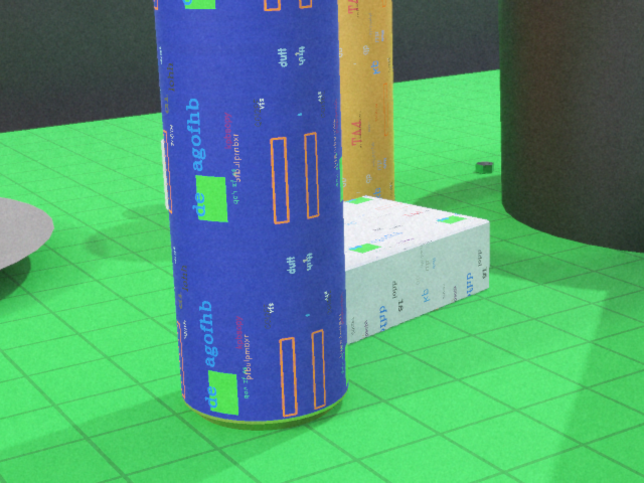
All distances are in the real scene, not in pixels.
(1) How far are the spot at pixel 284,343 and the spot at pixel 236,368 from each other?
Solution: 16mm.
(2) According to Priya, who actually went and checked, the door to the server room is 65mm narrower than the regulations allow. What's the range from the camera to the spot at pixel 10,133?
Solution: 843mm.
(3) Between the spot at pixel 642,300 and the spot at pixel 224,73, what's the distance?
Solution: 214mm.
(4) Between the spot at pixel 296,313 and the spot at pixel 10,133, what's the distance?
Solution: 556mm.
